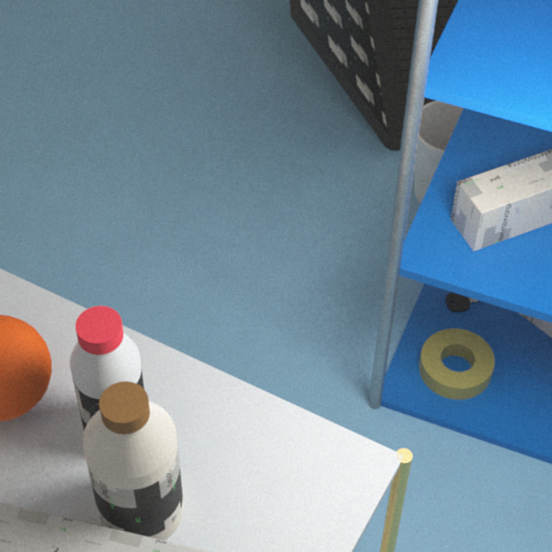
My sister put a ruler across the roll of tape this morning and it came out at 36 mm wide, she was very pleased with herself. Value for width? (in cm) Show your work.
Actual span = 3.6 cm (your figure)
Answer: 3.6 cm
